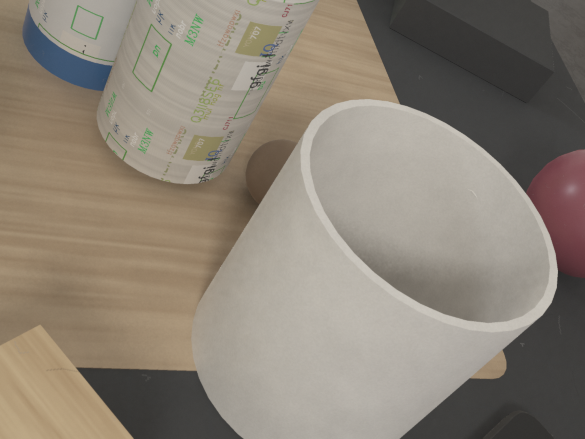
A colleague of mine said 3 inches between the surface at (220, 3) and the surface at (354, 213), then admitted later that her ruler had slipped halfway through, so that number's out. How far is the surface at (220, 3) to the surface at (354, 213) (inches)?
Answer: Approx. 4 inches.
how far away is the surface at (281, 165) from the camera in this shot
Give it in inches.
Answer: Approx. 13 inches.
